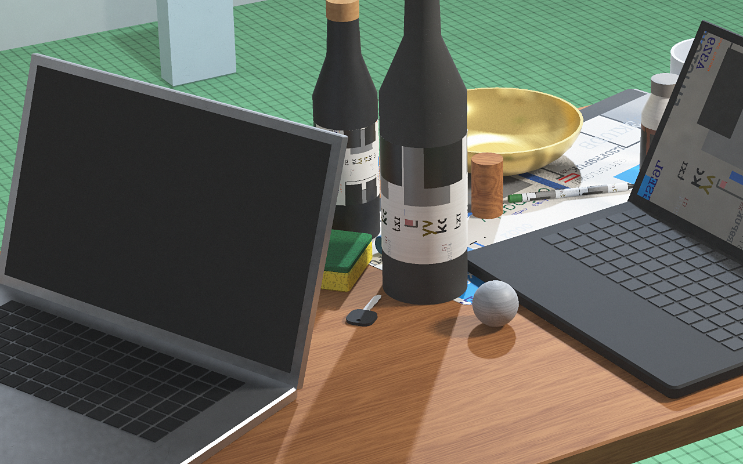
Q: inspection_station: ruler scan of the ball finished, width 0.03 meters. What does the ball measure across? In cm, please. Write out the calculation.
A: Physical span = 3.0 cm (given)
There's nothing to calculate: the width is 3.0 cm.
